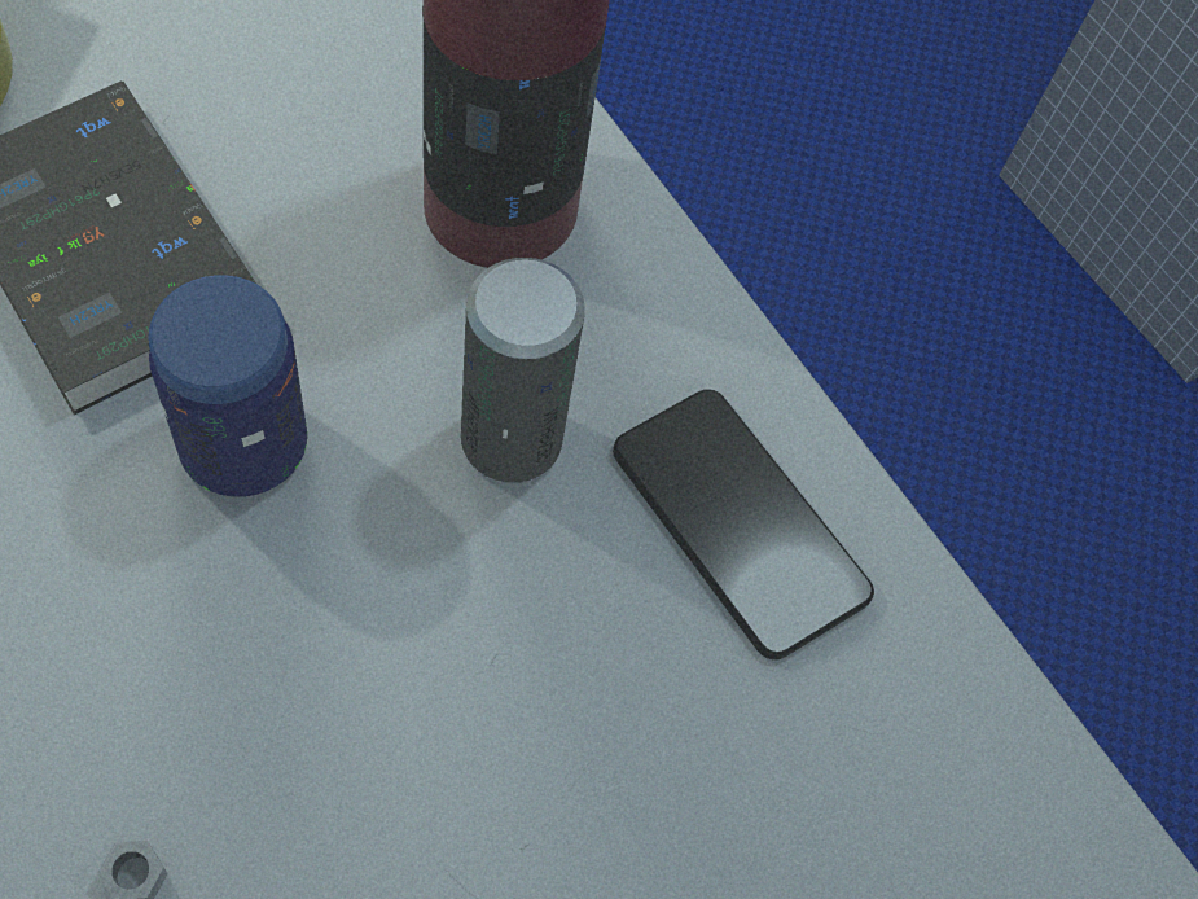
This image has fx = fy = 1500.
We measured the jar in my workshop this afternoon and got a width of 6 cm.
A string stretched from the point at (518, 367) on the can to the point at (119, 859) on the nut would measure 26 cm.
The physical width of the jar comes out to 6 cm.
